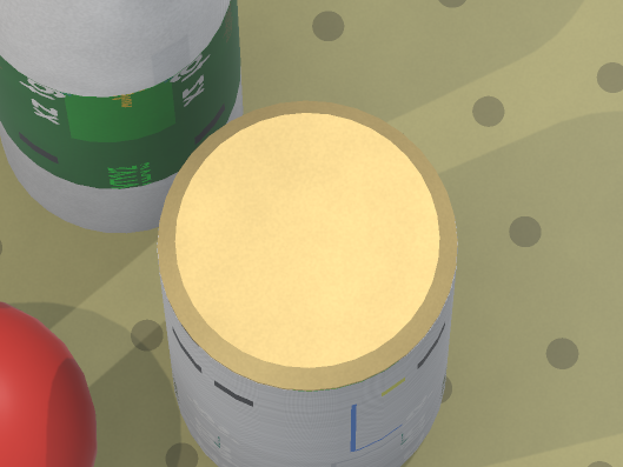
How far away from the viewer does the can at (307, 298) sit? ~109.5 centimeters
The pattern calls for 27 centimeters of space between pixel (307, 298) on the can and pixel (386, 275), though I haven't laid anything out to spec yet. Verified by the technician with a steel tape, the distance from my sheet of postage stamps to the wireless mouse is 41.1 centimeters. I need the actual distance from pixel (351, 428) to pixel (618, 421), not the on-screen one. ~10 centimeters
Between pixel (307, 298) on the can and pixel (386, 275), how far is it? ~1.8 centimeters
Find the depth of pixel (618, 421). ~121.3 centimeters
